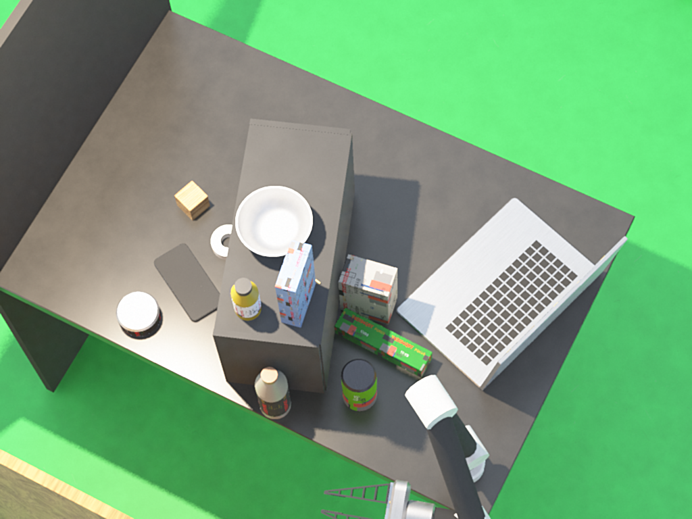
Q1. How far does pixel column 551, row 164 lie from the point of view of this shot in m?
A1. around 4.05 m

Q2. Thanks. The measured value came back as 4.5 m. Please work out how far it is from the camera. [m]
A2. 4.5 m

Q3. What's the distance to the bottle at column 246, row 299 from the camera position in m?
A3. around 3.15 m

